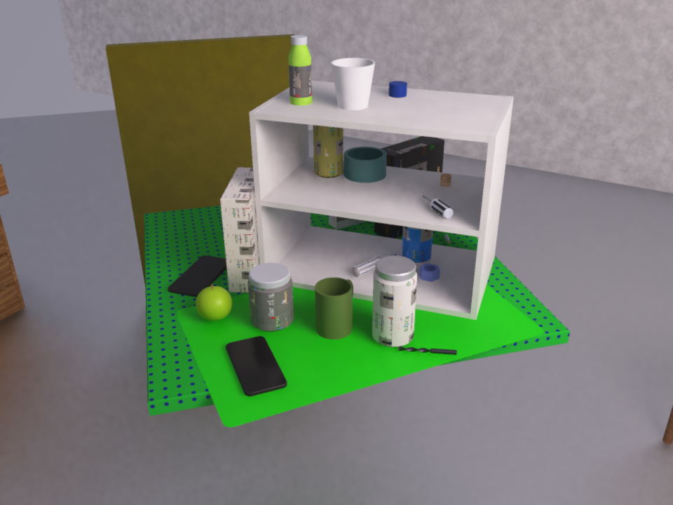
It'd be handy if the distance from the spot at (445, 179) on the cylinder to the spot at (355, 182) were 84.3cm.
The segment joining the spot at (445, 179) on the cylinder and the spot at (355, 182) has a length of 18.7cm.
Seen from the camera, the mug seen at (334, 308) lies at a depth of 119.9cm.
